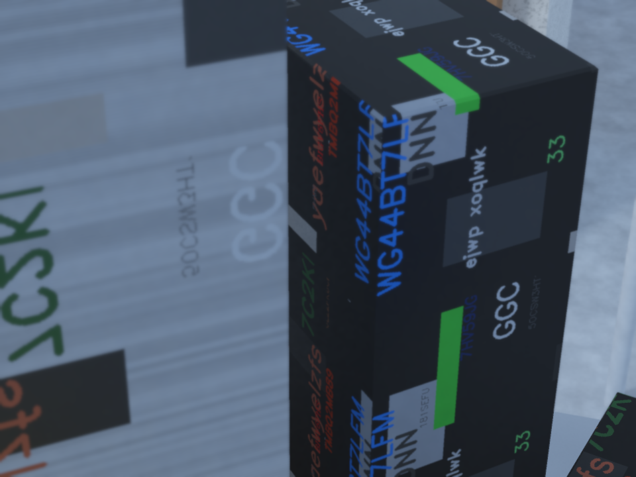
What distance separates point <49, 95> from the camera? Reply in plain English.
Roughly 21.5 centimeters.
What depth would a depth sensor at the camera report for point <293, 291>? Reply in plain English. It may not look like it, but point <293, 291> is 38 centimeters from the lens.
Using the given value, 38 centimeters.
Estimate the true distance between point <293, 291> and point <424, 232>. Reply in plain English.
It comes to 6.2 centimeters.
